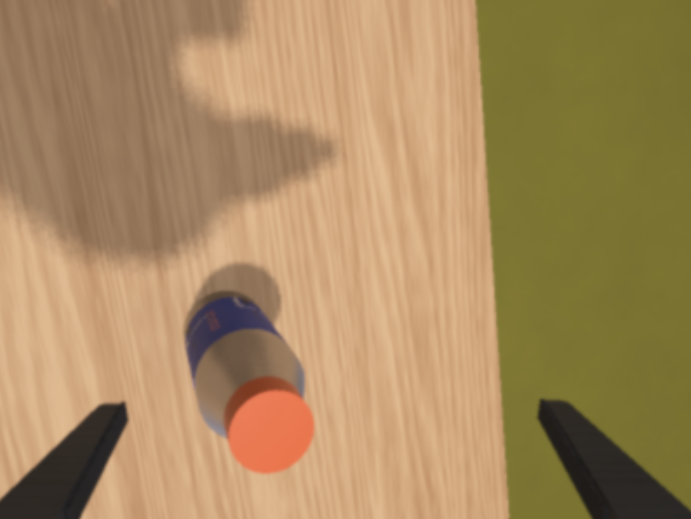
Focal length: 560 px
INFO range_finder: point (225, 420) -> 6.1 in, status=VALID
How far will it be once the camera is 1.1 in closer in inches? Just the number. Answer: 5
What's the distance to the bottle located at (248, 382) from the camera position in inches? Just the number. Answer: 6.2
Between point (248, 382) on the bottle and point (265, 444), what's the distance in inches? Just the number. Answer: 0.7
